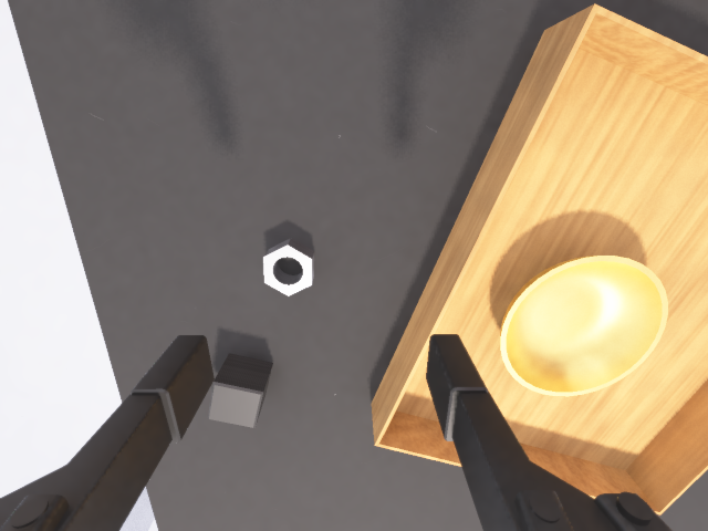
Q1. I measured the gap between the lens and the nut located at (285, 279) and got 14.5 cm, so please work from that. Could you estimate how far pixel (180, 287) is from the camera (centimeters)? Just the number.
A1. 15.2

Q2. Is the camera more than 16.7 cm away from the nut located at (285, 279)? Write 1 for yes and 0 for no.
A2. 0

